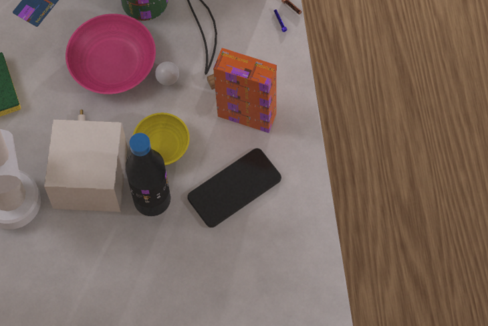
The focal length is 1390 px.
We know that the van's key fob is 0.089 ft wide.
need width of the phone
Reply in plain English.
Width-wise, the phone comes in at 0.2 ft.
